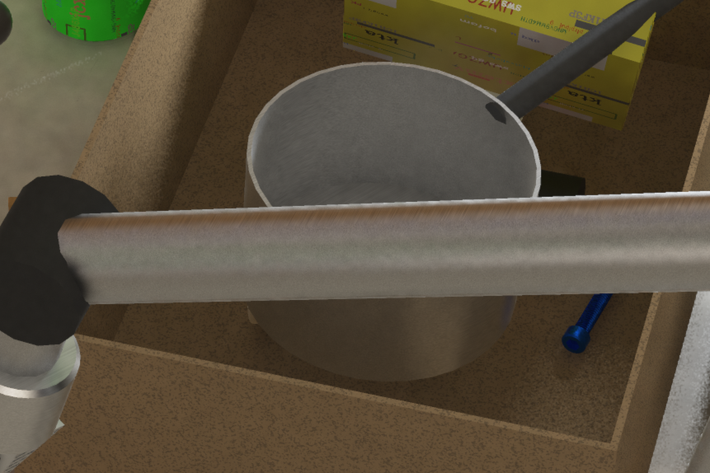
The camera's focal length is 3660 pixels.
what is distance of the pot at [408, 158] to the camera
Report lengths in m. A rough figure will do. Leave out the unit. 2.6
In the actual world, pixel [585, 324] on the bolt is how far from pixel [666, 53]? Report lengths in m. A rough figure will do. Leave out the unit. 0.3
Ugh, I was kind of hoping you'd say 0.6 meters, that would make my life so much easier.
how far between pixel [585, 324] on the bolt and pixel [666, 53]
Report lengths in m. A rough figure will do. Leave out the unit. 0.3
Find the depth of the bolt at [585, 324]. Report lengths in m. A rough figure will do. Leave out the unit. 2.6
